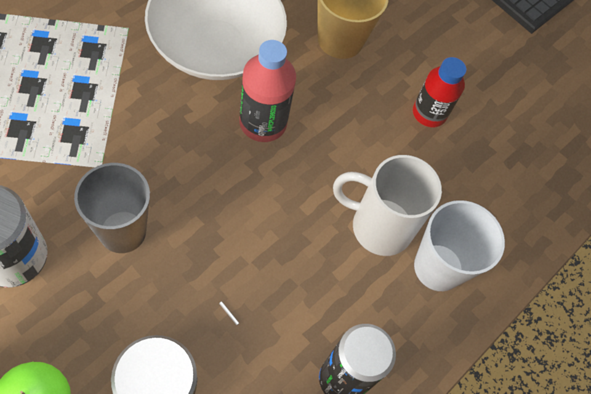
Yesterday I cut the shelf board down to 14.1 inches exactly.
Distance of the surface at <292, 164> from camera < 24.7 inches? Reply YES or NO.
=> NO
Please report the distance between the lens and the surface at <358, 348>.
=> 24.8 inches
